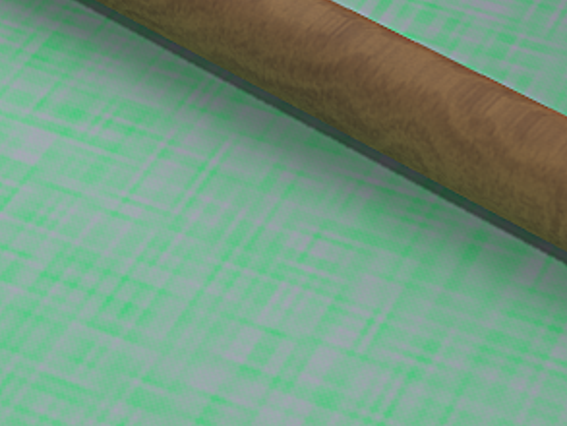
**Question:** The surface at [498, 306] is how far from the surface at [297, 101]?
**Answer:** ~66 mm.

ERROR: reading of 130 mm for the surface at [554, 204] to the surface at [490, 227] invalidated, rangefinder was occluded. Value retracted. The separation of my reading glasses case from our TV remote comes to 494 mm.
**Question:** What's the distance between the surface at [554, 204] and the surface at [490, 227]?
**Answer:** ~26 mm.

